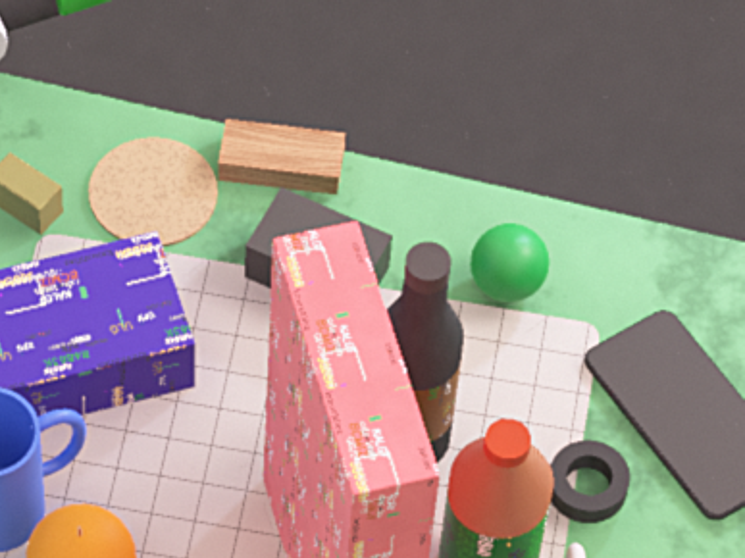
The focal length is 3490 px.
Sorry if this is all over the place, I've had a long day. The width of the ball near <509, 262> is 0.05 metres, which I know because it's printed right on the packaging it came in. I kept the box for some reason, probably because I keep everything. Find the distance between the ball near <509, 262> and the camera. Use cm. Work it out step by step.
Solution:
Physical size = 5.0 cm (as stated)
Edge pixels: (482, 290), (537, 235)
Apparent size = sqrt((537 - 482)**2 + (290 - 235)**2) = 78 px
Distance = focal length * physical size / apparent size = 3490 * 5.0 / 78 = 223.7 cm
